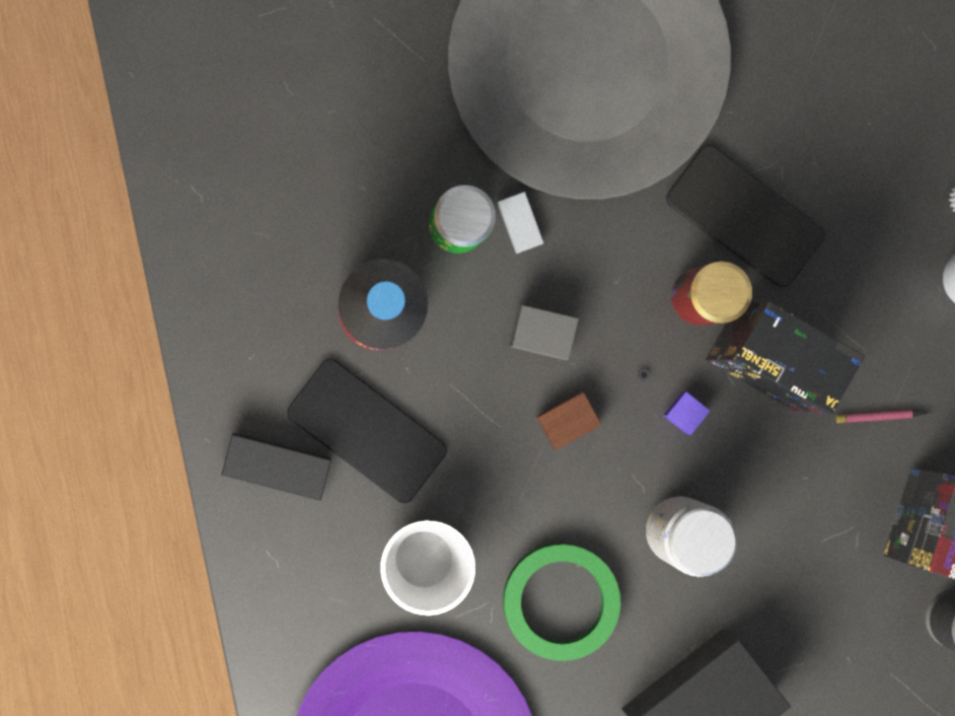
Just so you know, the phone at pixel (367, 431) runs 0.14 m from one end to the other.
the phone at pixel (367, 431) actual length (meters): 0.14
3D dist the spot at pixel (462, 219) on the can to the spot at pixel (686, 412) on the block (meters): 0.29
